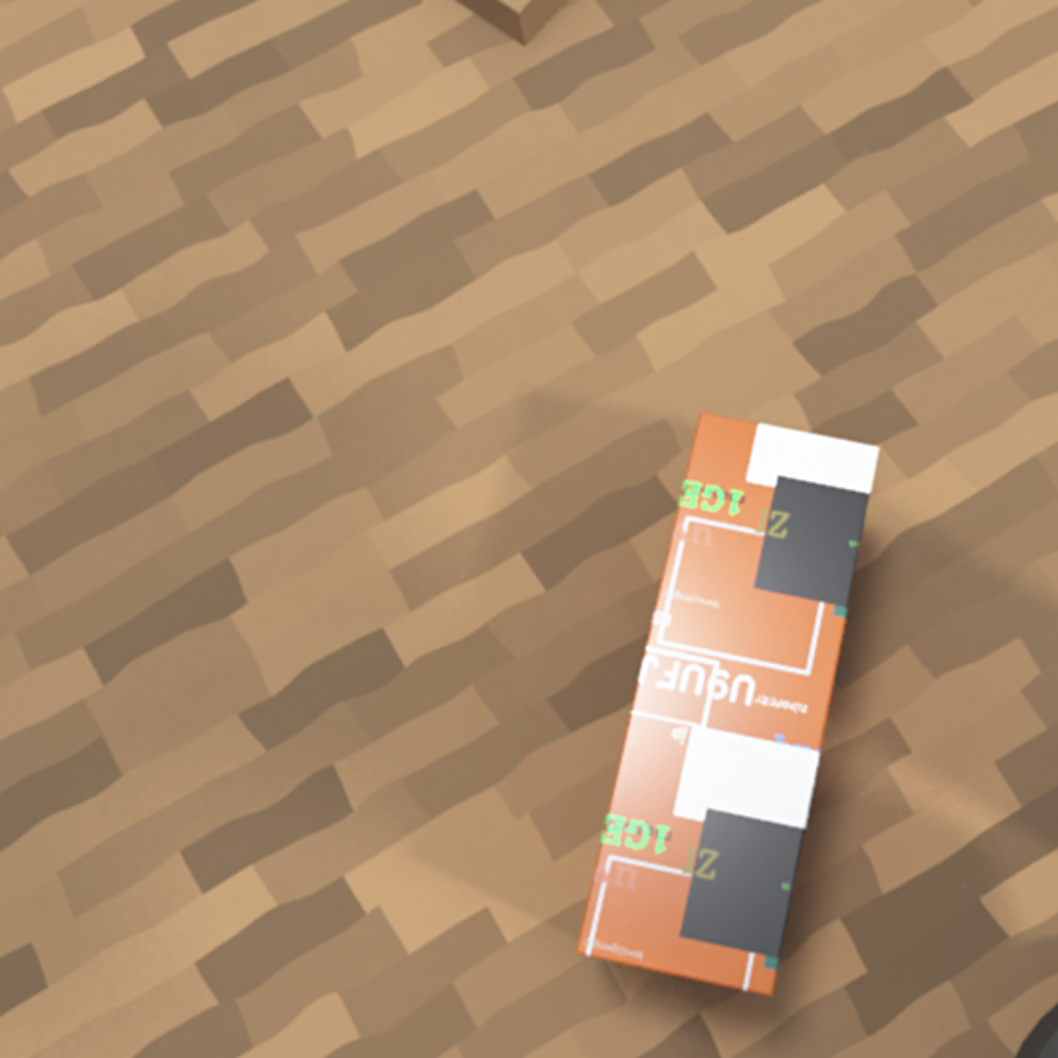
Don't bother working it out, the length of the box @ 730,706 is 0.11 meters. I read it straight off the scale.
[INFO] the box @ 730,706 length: 0.11 meters
